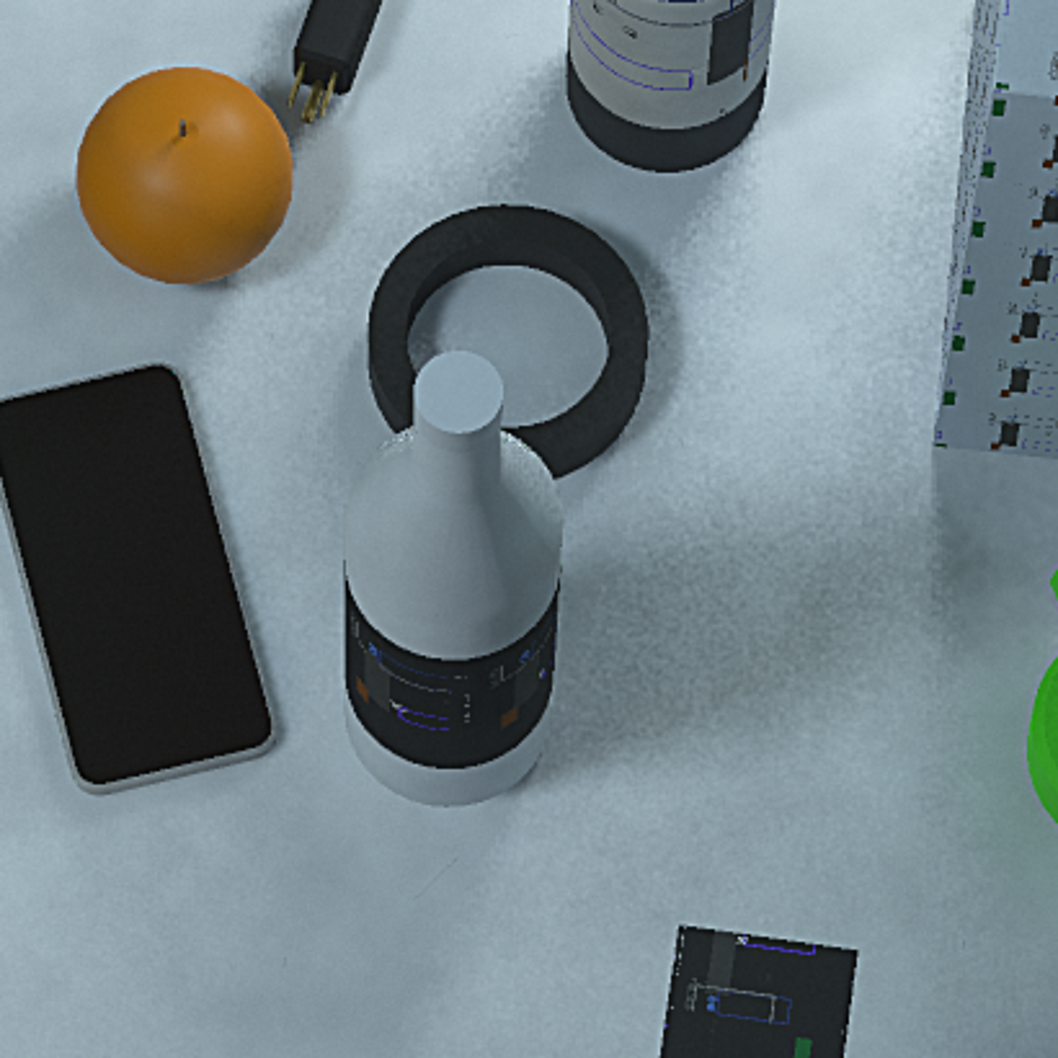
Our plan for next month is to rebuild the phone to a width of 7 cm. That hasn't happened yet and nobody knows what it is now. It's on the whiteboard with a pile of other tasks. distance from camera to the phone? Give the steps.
Actual size ≈ 7.8 cm
Edge pixels: (26, 605), (231, 552)
Size in pixels = √((231 - 26)² + (605 - 552)²) = 212 px
Focal length ≈ 8550 px
Distance from the camera = focal length × actual size / size in pixels = 8550 × 7.8 / 212 = 314.6 cm
